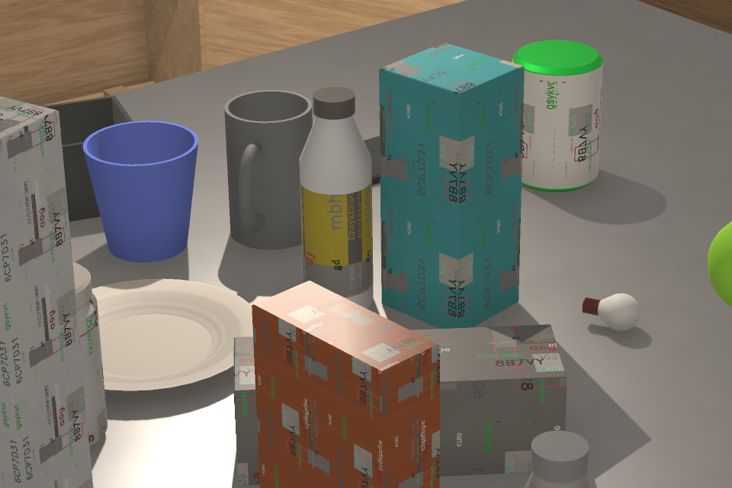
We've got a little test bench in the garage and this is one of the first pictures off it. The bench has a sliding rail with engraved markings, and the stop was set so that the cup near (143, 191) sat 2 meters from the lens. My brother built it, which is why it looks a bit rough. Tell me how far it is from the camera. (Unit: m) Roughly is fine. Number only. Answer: 2
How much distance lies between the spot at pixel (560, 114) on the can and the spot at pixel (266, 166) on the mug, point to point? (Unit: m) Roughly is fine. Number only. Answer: 0.4
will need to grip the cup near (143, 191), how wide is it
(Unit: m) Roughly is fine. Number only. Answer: 0.1
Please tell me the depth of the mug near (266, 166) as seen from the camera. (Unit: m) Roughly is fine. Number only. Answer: 2
